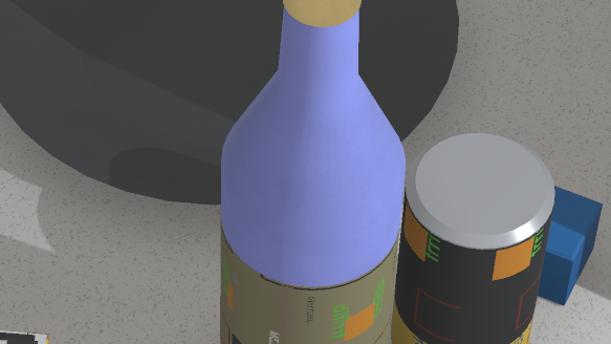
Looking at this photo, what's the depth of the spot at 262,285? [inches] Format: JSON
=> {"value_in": 39.6}
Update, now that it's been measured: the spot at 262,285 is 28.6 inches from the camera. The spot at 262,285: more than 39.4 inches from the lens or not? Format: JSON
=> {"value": false}
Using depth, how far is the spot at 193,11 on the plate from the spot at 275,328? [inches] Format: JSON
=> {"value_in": 8.8}
